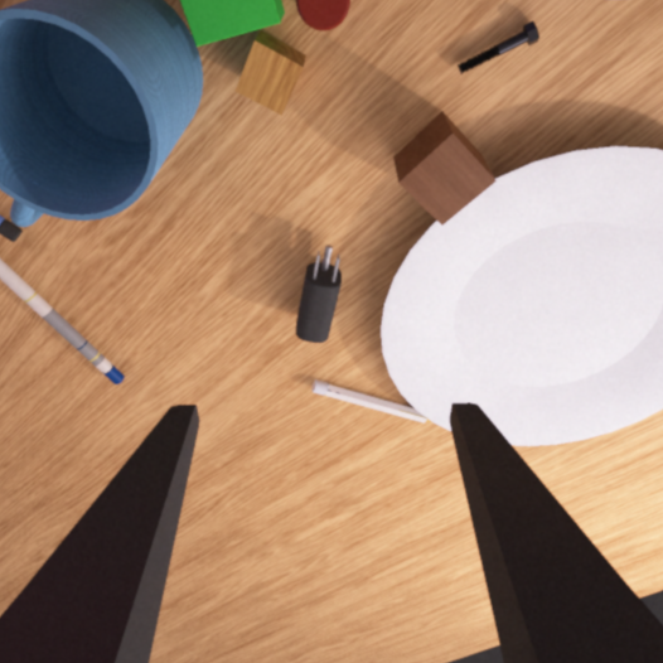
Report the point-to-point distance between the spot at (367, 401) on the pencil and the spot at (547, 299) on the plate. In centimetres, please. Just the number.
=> 15.7
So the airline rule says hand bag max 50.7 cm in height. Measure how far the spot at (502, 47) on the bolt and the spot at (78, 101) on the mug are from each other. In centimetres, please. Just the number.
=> 23.2
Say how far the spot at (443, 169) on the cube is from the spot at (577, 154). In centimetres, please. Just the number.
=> 7.9
